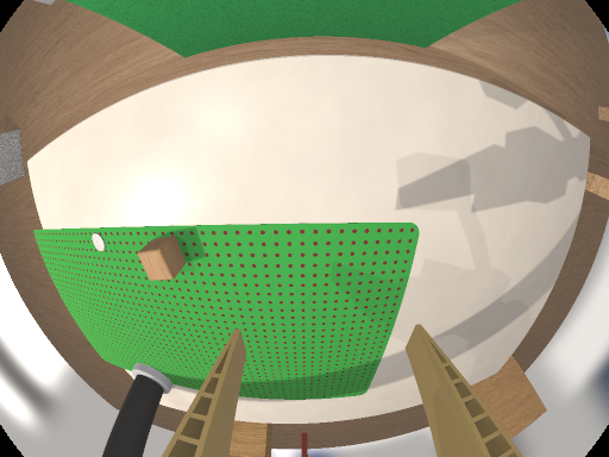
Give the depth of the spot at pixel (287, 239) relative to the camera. Depth: 7.9 inches.
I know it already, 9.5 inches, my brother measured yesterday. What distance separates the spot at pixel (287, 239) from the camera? That's given as 9.5 inches.
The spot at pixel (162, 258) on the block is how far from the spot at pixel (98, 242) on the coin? It comes to 6.3 inches.
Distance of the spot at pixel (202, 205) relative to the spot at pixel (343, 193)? I get 5.8 inches.
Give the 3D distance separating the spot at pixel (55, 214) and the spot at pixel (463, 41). 68.6 inches
